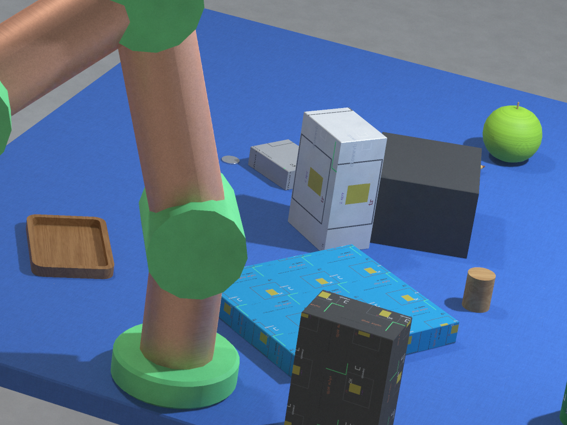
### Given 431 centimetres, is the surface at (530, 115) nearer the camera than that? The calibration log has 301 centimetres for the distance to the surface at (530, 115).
Yes.

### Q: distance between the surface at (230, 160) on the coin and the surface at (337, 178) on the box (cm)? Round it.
29 centimetres.

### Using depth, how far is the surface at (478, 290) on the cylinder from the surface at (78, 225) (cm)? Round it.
50 centimetres.

